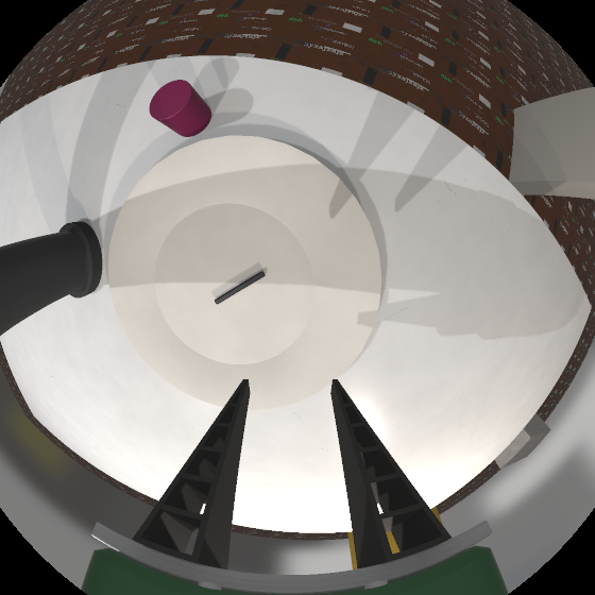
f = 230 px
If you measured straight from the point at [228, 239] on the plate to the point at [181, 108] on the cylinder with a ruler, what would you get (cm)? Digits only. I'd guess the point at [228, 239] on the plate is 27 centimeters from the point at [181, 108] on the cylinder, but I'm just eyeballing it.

11.5

